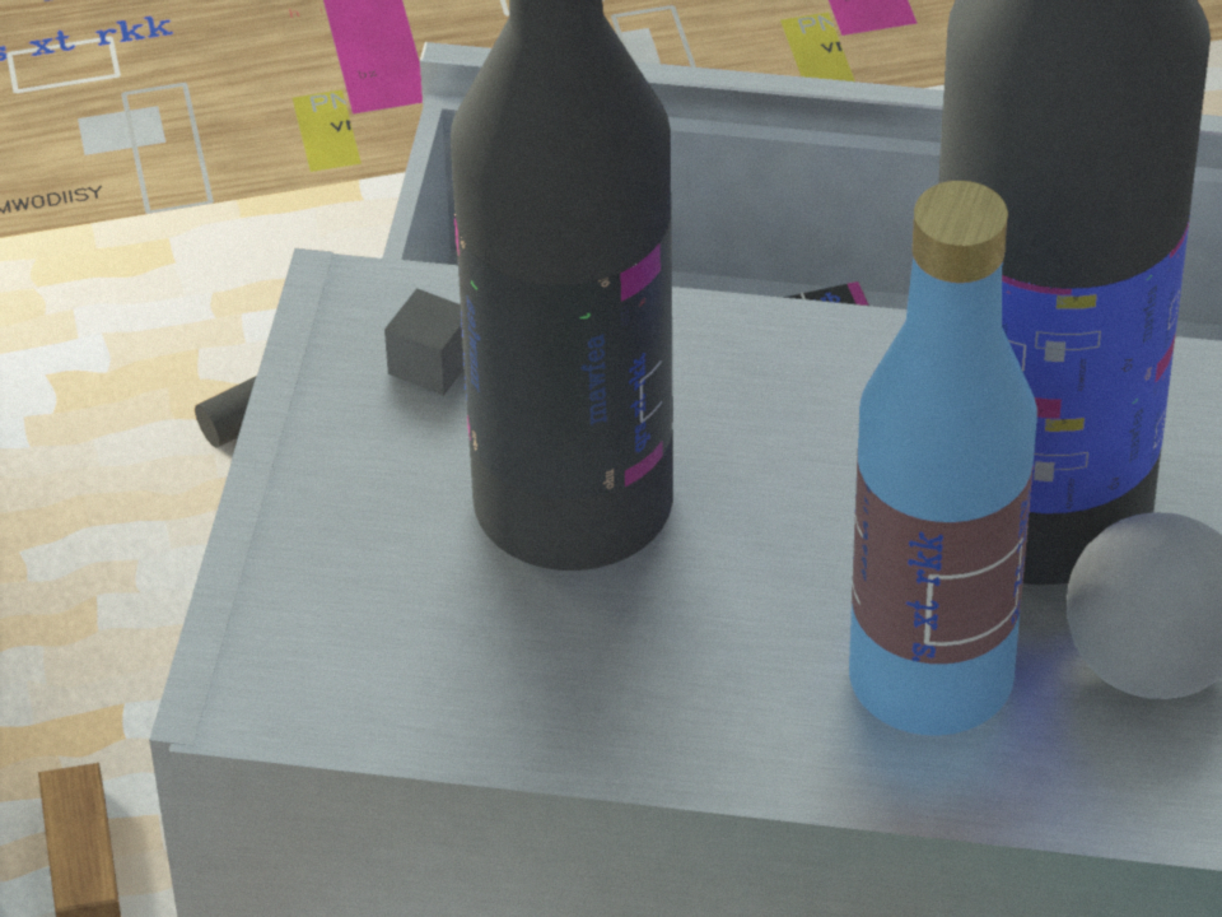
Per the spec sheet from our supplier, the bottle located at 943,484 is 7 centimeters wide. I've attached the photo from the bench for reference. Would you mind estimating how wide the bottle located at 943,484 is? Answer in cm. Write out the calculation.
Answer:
Actual size: about 7.0 cm (given)
Answer: 7.0 cm
